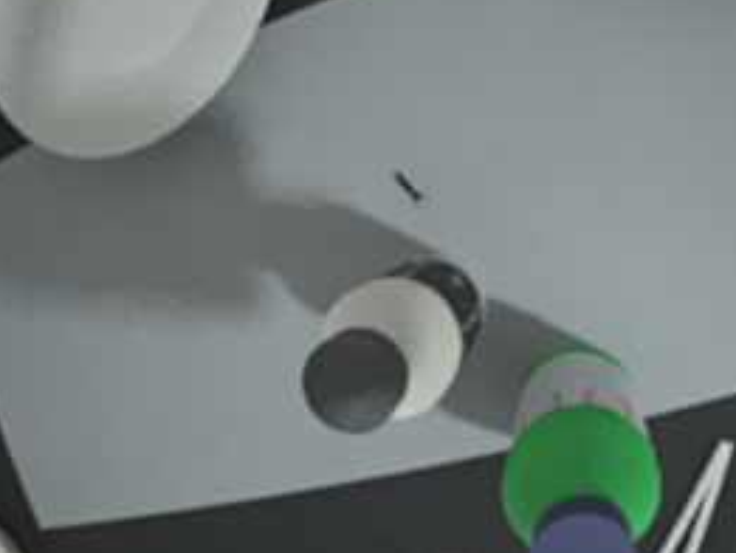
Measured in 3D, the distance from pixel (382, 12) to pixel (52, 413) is 31 cm.
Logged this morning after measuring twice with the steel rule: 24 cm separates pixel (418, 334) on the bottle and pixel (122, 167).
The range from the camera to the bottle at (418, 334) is 23 cm.
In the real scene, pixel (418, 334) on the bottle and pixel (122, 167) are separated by 24 cm, point to point.
